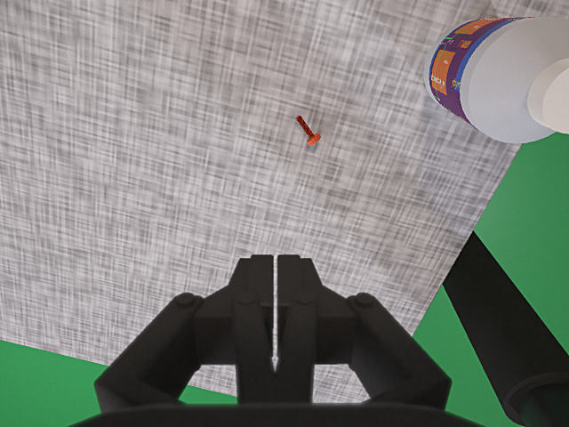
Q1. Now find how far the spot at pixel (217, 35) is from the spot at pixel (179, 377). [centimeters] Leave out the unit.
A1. 25.8

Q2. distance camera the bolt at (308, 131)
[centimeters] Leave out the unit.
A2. 29.9

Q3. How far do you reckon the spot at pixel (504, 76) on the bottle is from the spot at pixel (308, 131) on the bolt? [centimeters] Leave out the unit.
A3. 14.7

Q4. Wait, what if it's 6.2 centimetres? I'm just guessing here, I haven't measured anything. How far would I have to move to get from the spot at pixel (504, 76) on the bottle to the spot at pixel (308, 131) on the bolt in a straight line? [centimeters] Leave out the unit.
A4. 14.7

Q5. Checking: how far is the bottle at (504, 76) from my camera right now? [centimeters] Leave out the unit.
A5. 18

